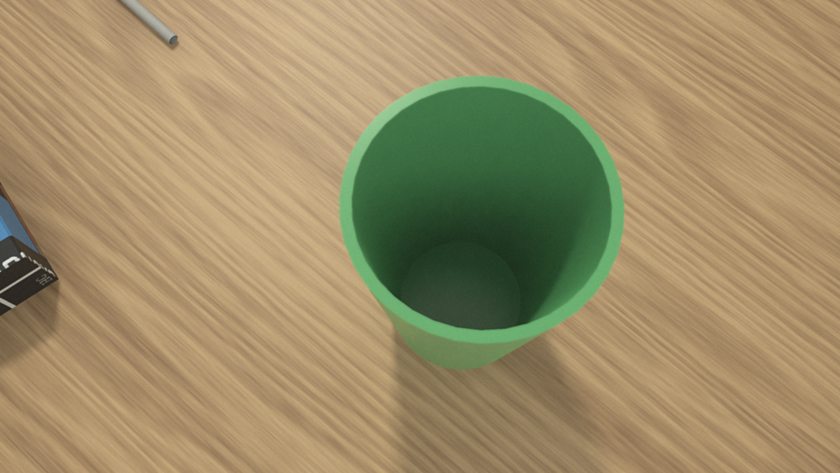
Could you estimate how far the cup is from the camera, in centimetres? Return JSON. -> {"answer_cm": 27.1}
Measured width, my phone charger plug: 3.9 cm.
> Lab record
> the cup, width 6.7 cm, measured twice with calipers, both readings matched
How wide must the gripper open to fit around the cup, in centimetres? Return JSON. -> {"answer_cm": 6.7}
